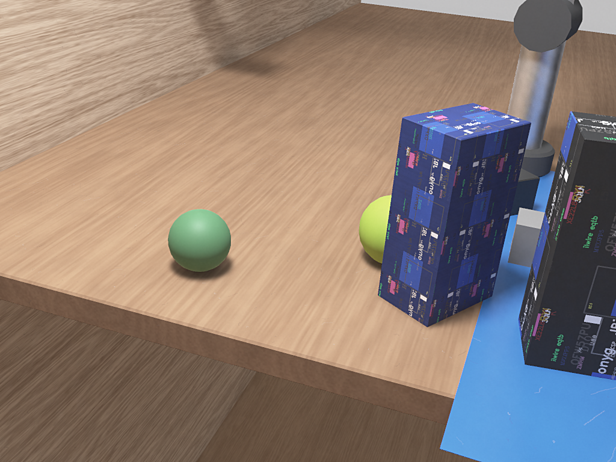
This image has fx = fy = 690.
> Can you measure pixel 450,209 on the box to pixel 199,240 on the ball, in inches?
8.6
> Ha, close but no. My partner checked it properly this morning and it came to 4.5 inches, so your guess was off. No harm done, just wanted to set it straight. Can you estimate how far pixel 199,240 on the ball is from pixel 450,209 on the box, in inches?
4.5
